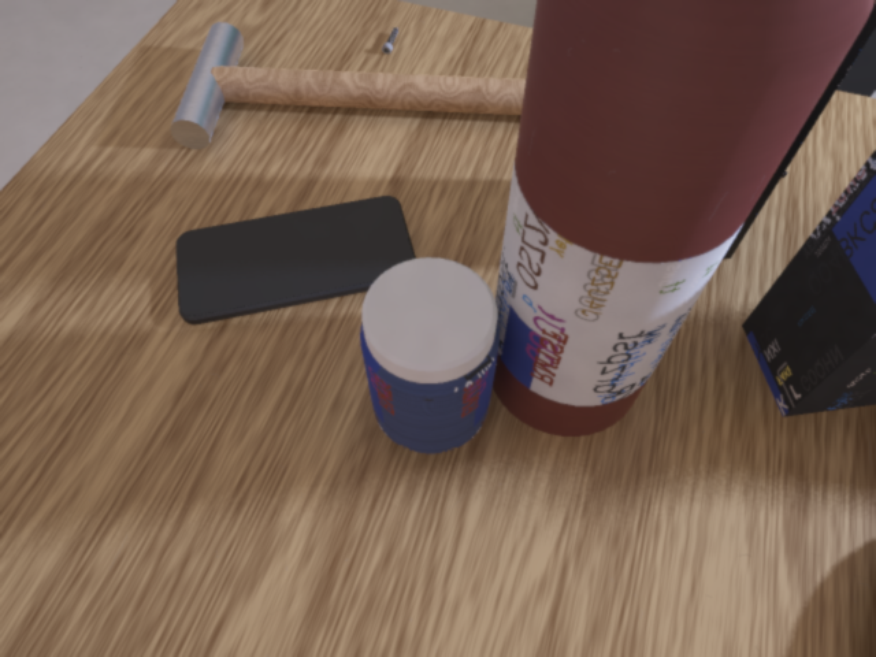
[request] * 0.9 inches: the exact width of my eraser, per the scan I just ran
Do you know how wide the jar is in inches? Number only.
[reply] 2.3
